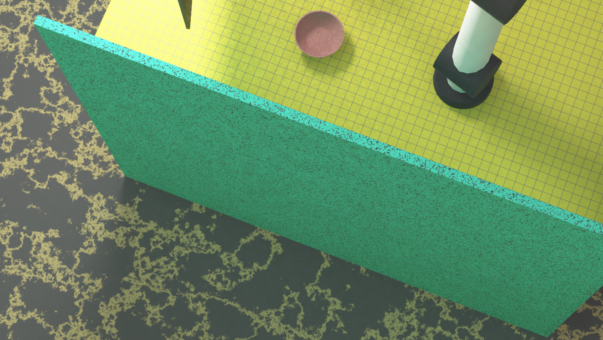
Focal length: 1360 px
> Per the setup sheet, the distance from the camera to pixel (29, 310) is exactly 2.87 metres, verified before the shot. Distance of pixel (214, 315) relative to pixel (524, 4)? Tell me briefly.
It comes to 0.97 metres.
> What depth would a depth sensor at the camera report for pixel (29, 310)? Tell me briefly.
That's 2.87 metres.
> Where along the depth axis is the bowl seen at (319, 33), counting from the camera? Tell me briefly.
2.33 metres.
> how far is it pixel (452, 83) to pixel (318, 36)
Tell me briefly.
I get 0.25 metres.
